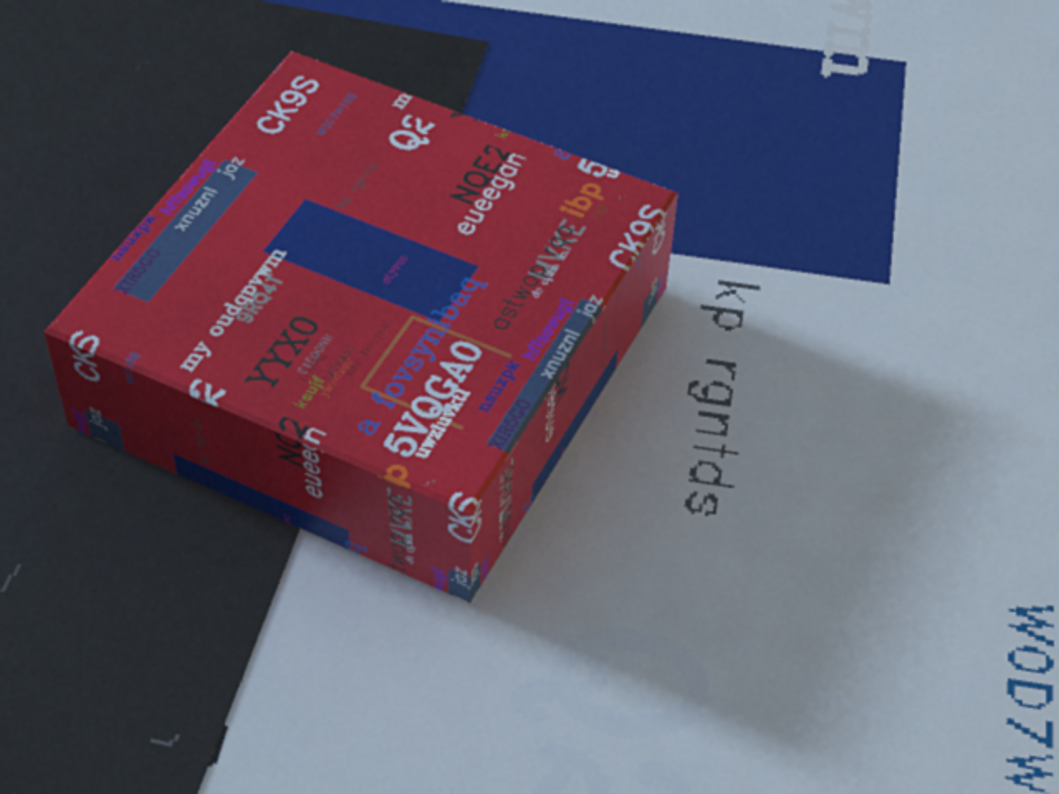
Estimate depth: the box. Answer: 13.3 inches
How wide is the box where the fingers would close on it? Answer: 3.4 inches
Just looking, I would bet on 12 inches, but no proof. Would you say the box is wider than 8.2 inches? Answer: no
